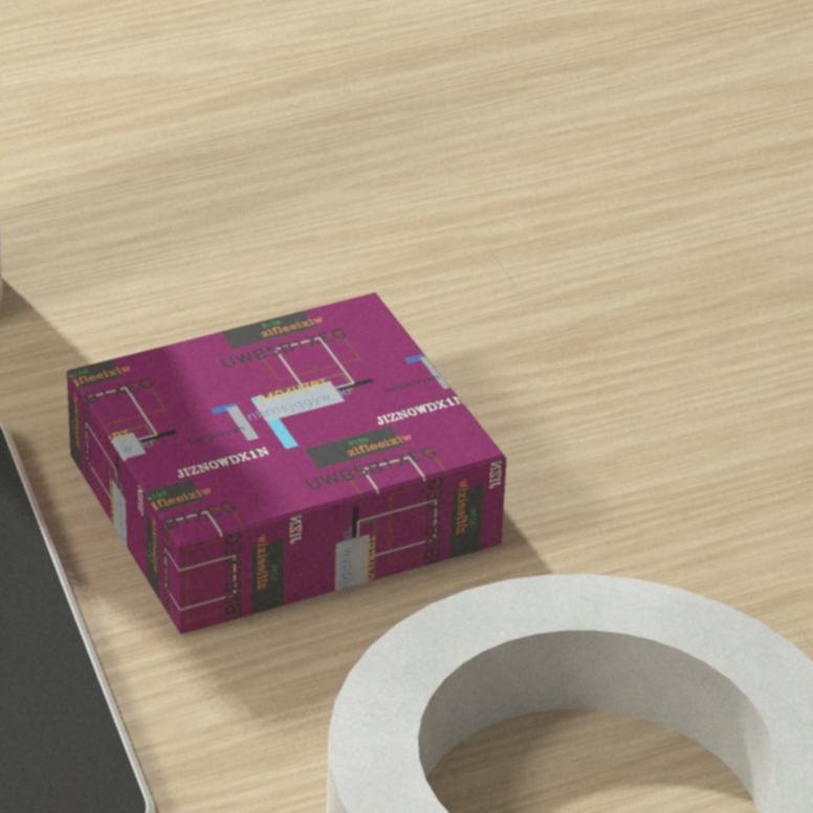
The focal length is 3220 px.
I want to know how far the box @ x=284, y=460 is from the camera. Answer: 76.4 cm
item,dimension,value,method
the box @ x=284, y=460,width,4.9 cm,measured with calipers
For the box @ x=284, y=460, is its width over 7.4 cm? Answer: no
